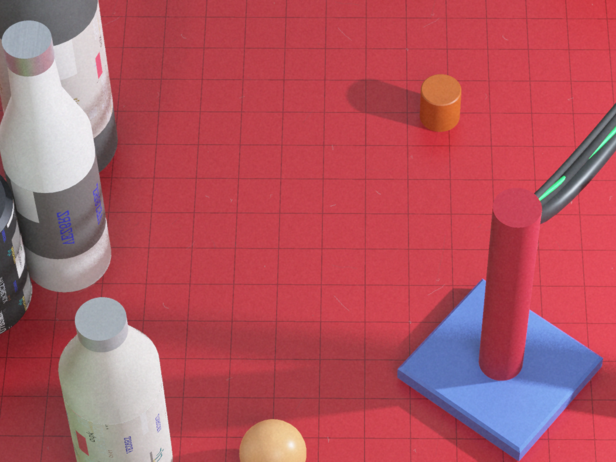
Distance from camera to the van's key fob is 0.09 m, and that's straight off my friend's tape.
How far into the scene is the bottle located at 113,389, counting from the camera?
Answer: About 1.28 m
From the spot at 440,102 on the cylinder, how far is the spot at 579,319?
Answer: About 0.19 m
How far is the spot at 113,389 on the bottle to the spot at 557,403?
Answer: About 0.3 m
